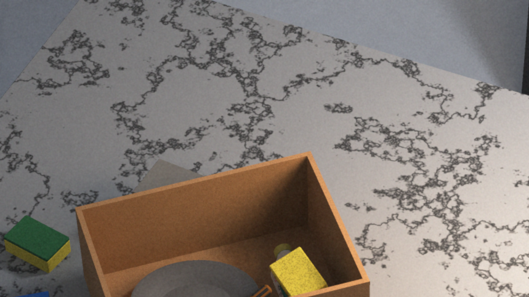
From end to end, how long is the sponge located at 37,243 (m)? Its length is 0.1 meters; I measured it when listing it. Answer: It's 0.1 meters.
